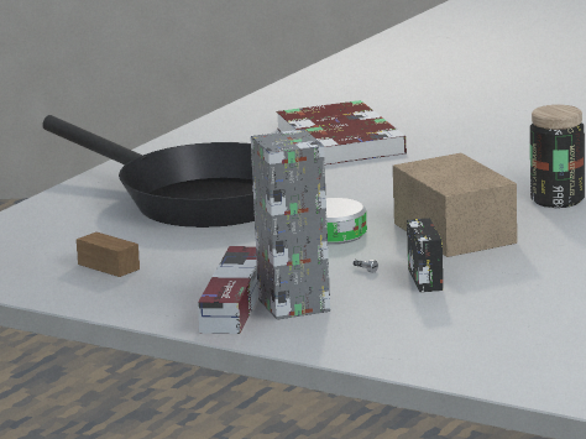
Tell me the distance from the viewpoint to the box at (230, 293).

3.09 metres

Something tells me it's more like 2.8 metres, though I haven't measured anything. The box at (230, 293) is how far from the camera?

3.09 metres

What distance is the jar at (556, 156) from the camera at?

3.42 metres

